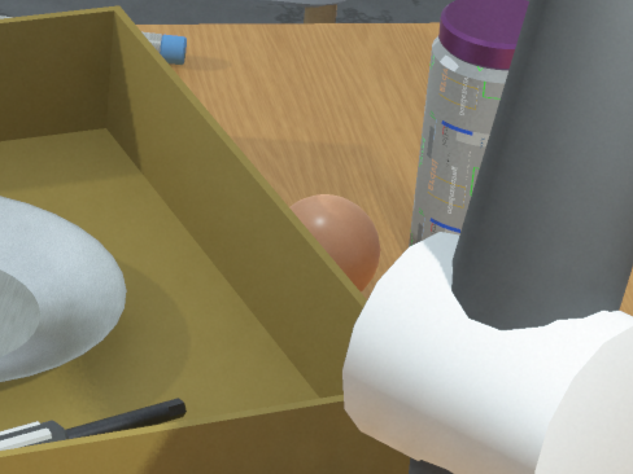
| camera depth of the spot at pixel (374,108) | 2.14 m |
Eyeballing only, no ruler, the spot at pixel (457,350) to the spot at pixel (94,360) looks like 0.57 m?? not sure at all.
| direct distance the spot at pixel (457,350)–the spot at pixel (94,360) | 0.38 m |
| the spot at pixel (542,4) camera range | 1.51 m |
